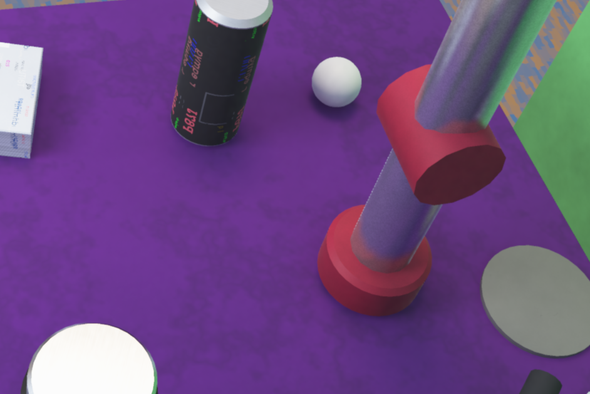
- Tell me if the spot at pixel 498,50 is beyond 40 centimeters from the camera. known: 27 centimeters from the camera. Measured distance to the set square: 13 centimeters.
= no
